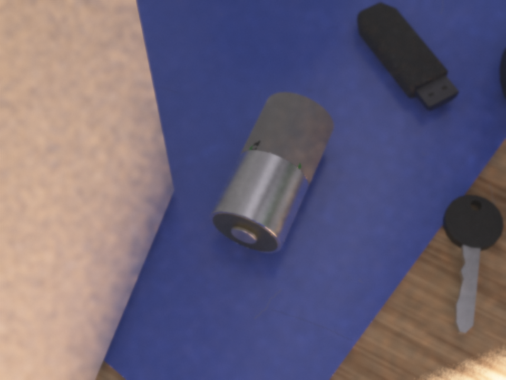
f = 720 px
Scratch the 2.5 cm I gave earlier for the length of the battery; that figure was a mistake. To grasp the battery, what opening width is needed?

around 2.5 cm

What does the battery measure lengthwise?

around 5.5 cm

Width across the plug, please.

around 1.8 cm

